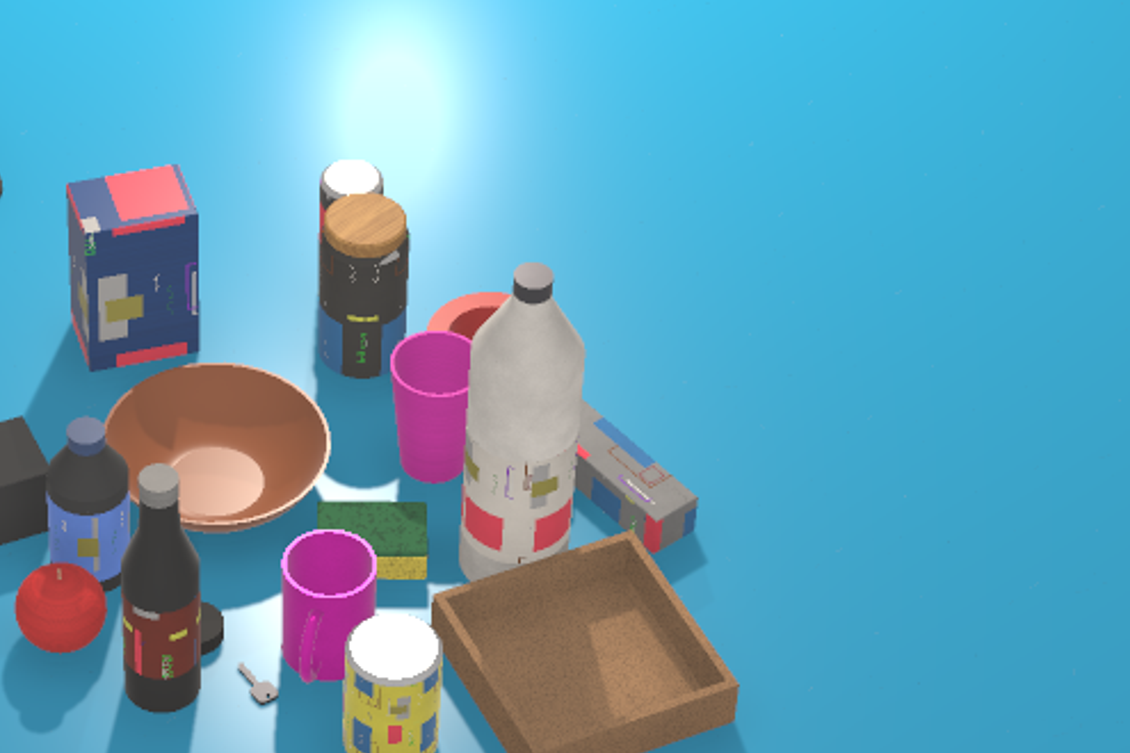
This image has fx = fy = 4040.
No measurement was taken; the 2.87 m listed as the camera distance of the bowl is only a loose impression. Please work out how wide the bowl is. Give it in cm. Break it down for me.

Distance ≈ 329.3 cm
Edge pixels: (115, 448), (329, 448)
Size in the image = 329 − 115 = 214 px
Actual size = distance × size in the image ÷ focal length = 329.3 × 214 ÷ 4040 = 17.4 cm
